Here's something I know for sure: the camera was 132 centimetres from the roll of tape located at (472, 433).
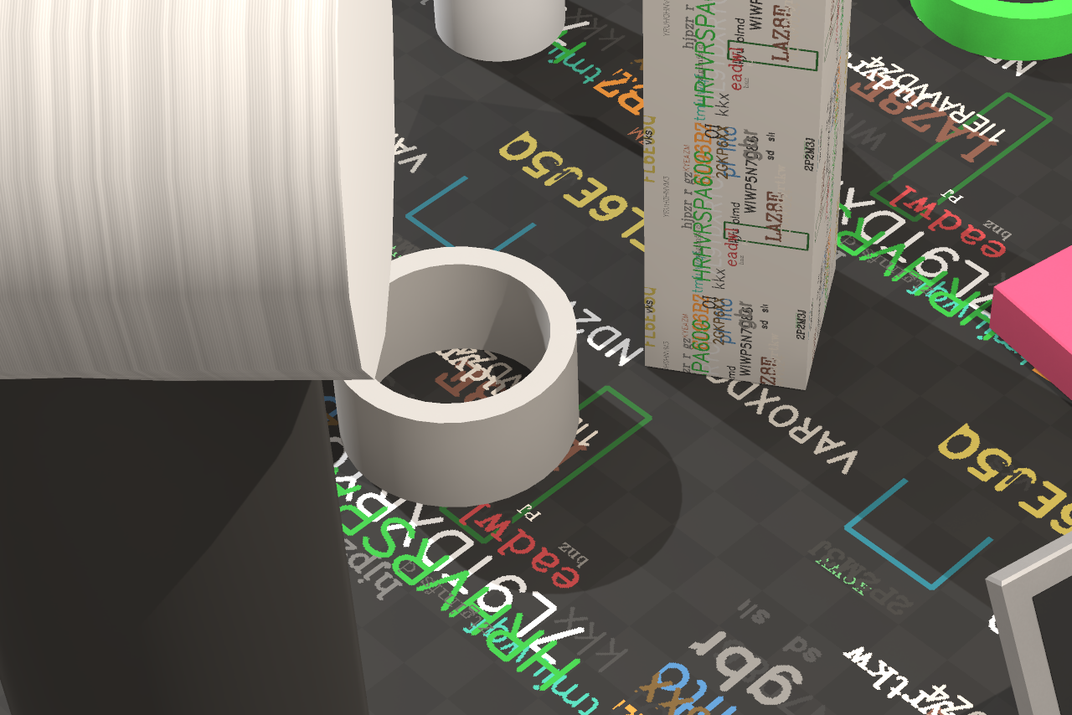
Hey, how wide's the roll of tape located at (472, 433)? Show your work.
Depth ~ 132.0 cm (given)
Edges: (333, 380), (577, 373)
Span in the image = sqrt((577 - 333)**2 + (380 - 373)**2) = 244 px
Focal length ~ 2870 px
True span = depth * span in the image / focal length = 132.0 * 244 / 2870 = 11.2 cm
